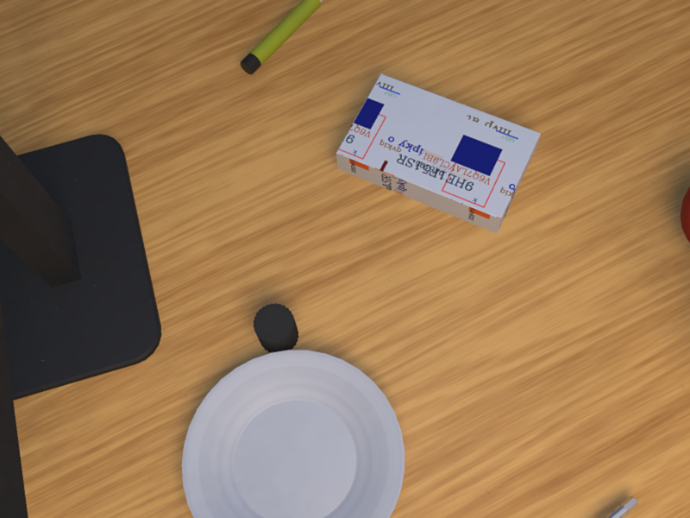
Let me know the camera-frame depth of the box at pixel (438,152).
About 686 millimetres.

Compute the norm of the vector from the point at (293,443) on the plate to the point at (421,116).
Somewhere around 291 millimetres.

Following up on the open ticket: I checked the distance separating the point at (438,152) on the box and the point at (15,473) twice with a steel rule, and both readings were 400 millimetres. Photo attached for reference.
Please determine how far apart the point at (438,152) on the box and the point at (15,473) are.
The stated value is 400 millimetres.

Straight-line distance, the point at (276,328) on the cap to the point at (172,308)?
Straight line: 101 millimetres.

